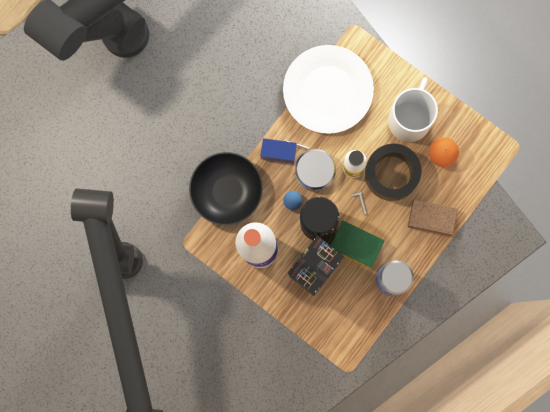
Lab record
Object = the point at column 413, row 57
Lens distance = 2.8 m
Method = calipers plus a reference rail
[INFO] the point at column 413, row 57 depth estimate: 2.8 m
